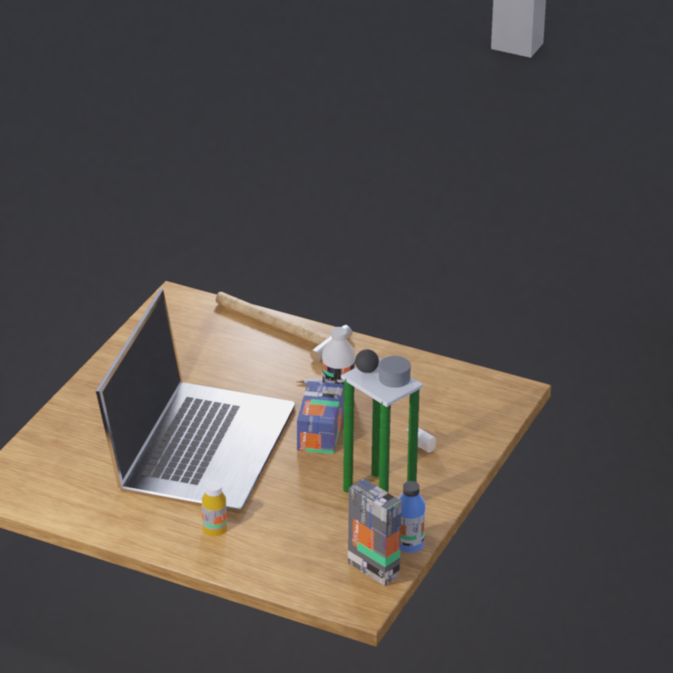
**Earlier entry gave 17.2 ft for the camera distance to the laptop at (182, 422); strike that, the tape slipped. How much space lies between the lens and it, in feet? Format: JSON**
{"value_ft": 16}

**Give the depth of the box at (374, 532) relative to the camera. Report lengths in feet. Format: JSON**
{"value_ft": 14.6}

